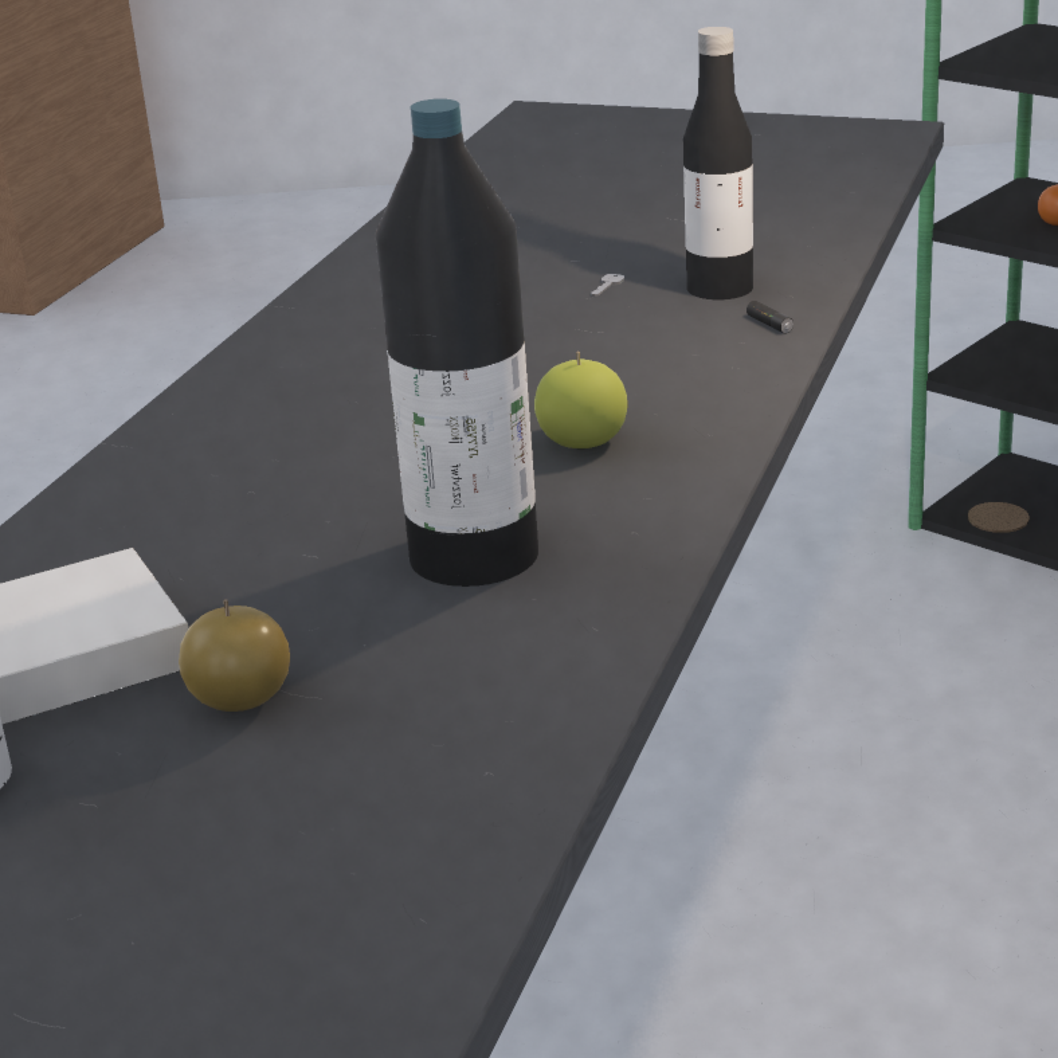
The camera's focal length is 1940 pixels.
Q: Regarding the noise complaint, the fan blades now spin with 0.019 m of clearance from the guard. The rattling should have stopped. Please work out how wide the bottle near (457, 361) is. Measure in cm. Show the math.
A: Depth: about 122.1 cm
Endpoints: (387, 349), (523, 335)
Span in pixels = sqrt((523 - 387)^2 + (349 - 335)^2) = 137 px
Physical span = depth * span in pixels / focal length = 122.1 * 137 / 1940 = 8.6 cm
